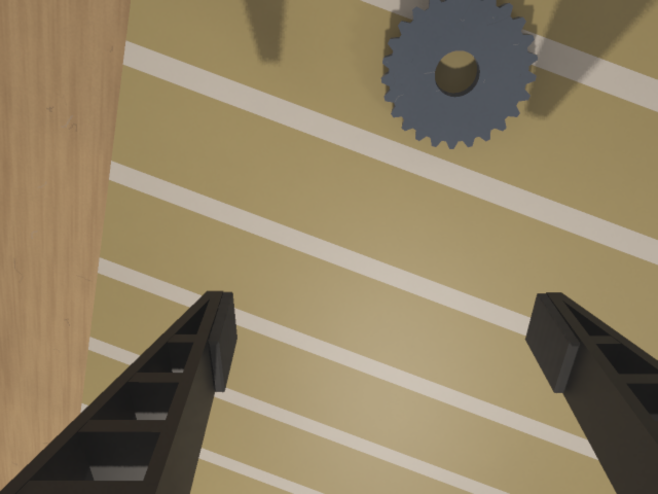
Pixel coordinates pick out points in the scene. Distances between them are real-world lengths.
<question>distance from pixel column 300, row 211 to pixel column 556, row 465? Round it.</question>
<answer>14 cm</answer>
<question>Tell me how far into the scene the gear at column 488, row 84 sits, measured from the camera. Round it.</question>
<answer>13 cm</answer>
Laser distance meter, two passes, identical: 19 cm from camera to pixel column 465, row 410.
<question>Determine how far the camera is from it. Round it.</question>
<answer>19 cm</answer>
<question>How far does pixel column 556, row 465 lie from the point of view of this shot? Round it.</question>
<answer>19 cm</answer>
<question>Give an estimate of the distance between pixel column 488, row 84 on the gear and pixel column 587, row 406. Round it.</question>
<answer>8 cm</answer>
